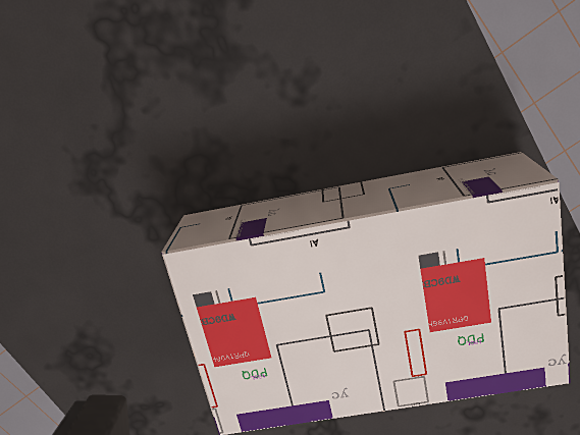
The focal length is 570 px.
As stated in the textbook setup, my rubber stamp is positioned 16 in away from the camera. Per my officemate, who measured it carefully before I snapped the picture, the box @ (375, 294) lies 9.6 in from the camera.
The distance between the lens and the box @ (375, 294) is 9.6 in.
